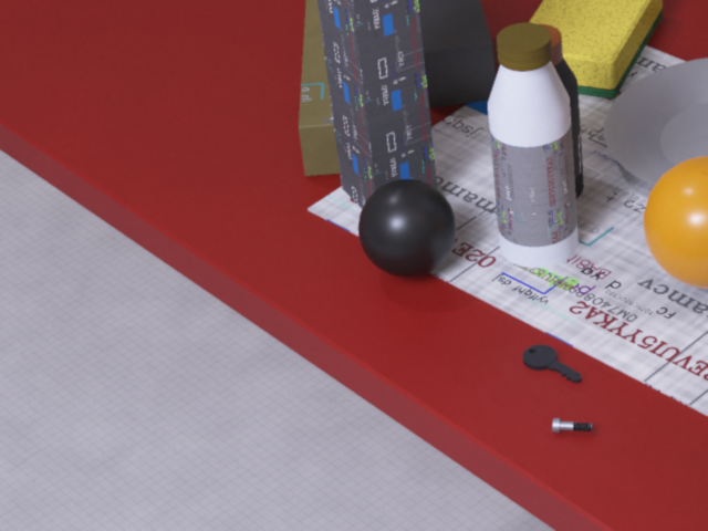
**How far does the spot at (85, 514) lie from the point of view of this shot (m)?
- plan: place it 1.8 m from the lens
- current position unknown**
2.4 metres.

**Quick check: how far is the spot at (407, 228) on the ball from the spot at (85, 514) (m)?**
1.07 metres.

